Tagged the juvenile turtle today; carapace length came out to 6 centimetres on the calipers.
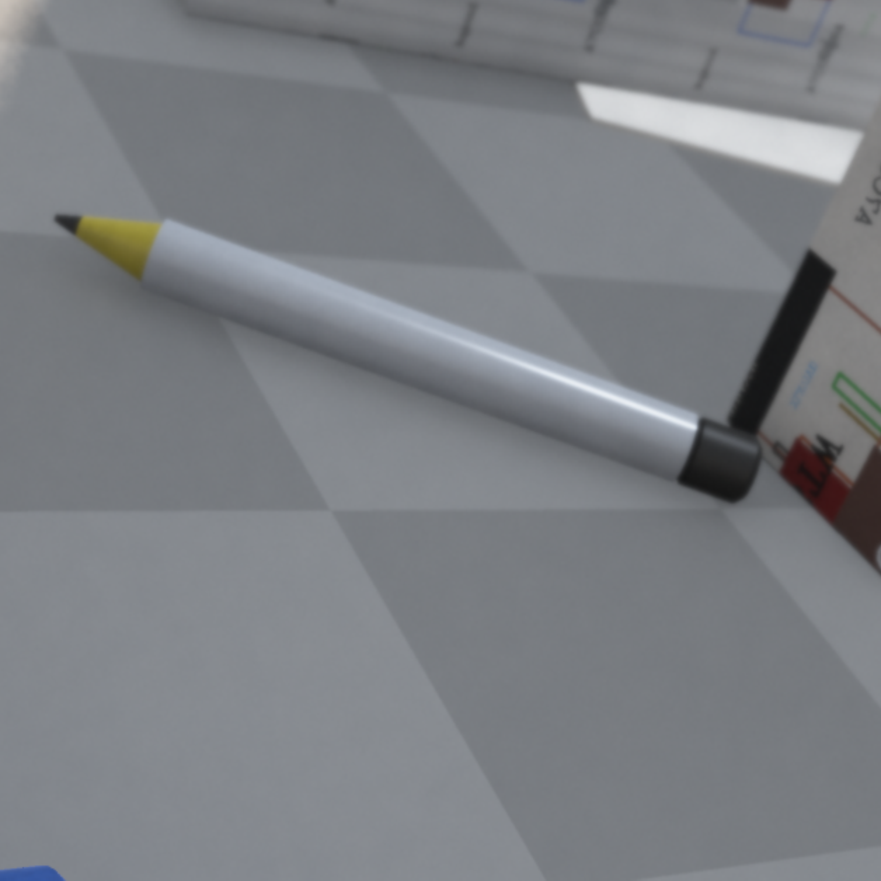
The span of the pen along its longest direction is 9 centimetres.
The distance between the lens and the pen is 25 centimetres.
